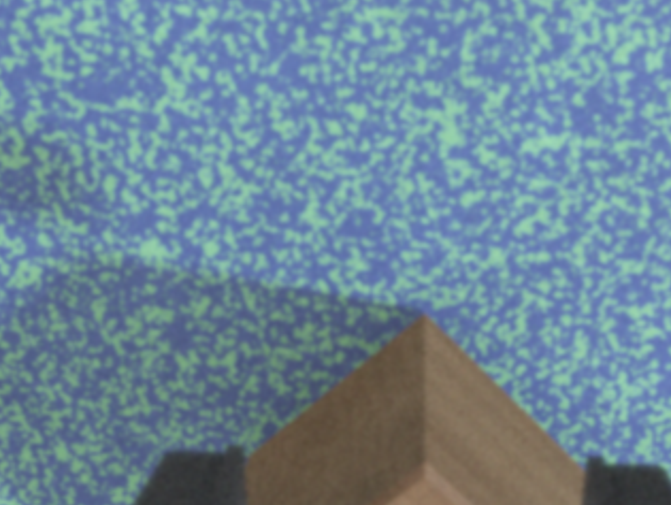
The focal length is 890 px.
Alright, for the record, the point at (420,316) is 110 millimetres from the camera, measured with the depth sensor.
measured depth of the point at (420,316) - 110 millimetres
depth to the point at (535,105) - 98 millimetres
